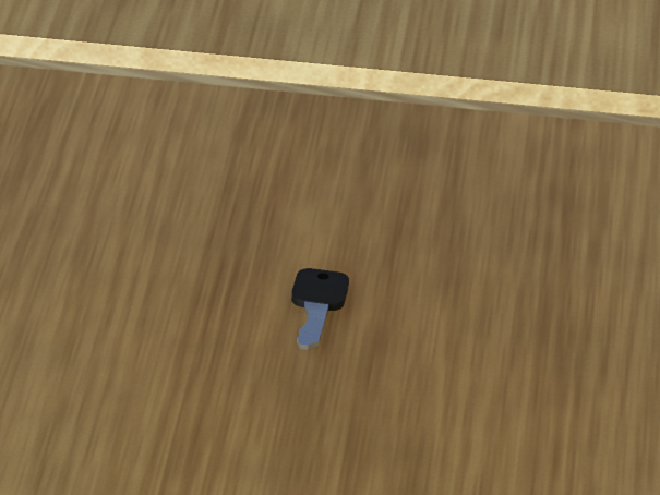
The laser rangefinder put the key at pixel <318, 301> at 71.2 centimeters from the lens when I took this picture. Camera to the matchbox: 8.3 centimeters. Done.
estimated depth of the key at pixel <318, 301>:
71.2 centimeters
